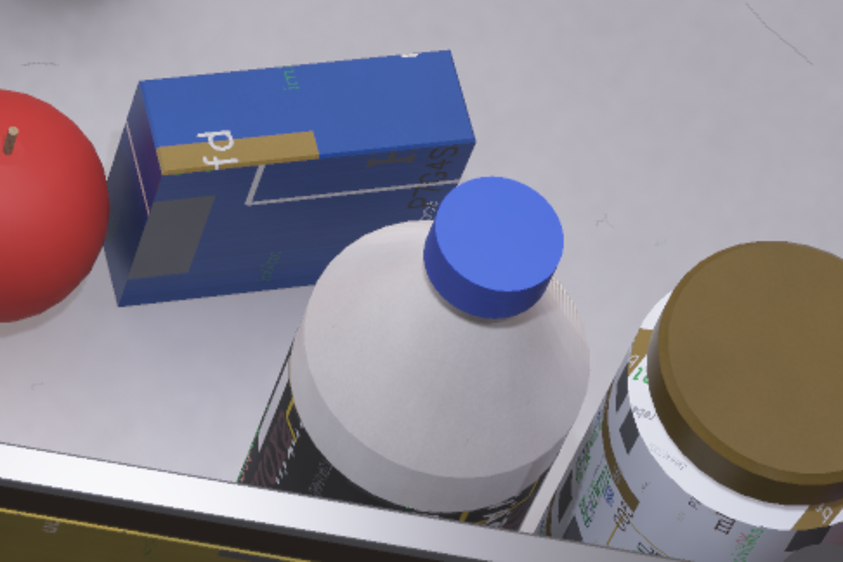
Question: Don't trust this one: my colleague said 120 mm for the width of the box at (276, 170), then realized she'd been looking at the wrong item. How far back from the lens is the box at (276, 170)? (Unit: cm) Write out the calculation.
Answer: Real span: about 9.3 cm
Endpoints: (110, 195), (467, 159)
Apparent span = sqrt((467 - 110)^2 + (195 - 159)^2) = 359 px
Focal length: about 5060 px
Depth = focal length * real span / apparent span = 5060 * 9.3 / 359 = 131.1 cm
